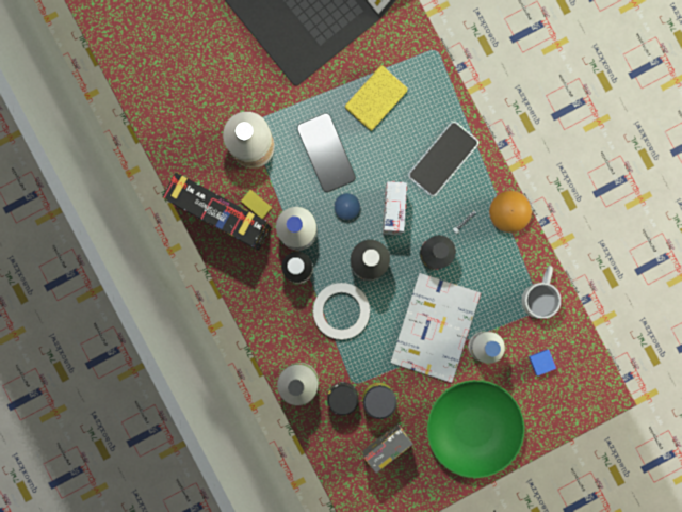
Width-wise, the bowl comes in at 0.6 ft.
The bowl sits 11.9 ft from the camera.
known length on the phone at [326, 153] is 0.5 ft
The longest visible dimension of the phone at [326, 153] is 0.5 ft.
